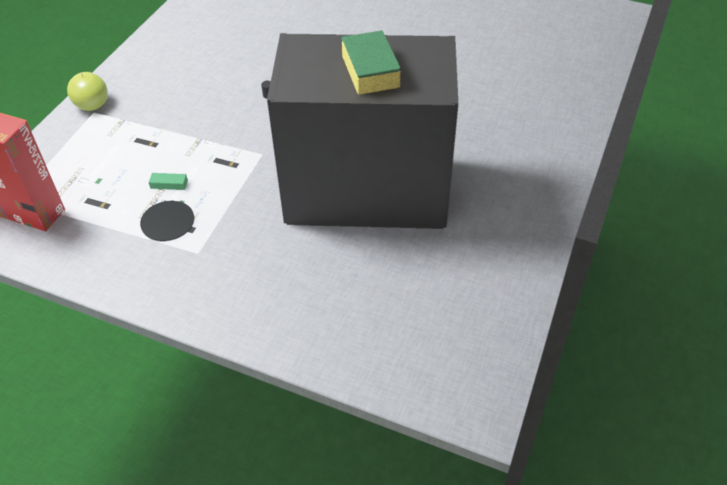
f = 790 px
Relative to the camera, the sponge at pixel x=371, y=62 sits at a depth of 1.21 meters.
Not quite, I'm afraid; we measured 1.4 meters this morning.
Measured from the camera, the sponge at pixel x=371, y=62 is 1.4 meters away.
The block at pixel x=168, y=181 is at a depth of 1.71 meters.
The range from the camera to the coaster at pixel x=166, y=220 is 1.65 meters.
